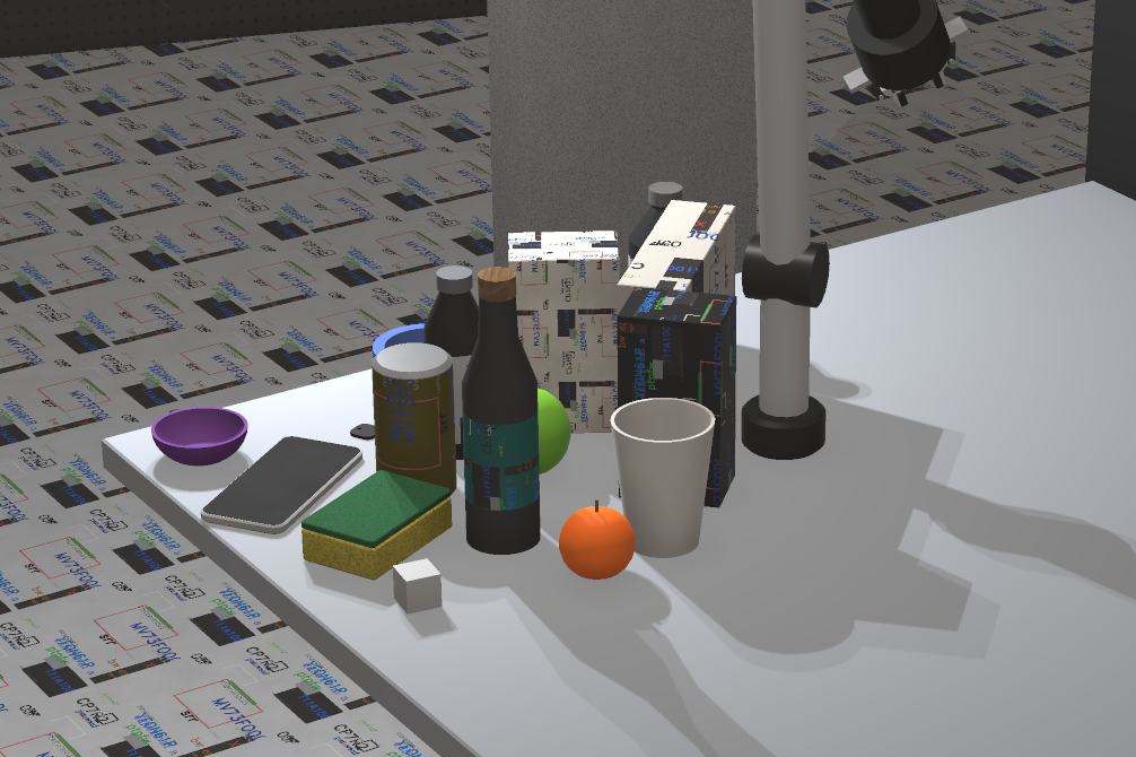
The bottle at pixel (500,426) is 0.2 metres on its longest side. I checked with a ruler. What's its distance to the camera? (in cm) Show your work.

True span ≈ 20.0 cm (your figure)
Opposite edges: (497, 267), (503, 554)
Span in the image = √((503 - 497)² + (554 - 267)²) = 287 px
Focal length ≈ 3380 px
Depth = focal length · true span / span in the image = 3380 · 20.0 / 287 = 235.5 cm
